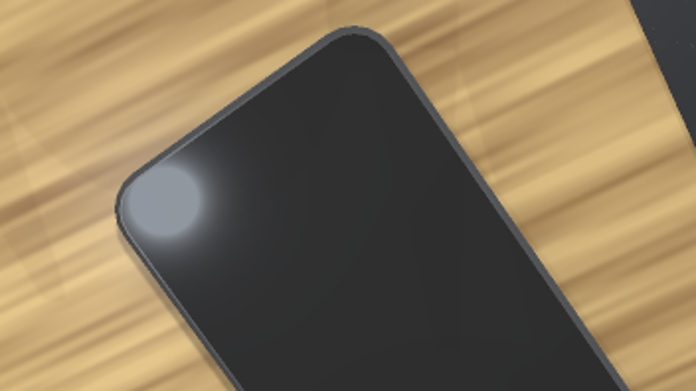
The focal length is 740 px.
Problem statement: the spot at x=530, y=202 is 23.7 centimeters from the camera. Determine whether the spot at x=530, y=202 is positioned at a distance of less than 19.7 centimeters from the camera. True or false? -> false
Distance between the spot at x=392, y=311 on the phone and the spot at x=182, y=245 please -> 6.6 centimeters
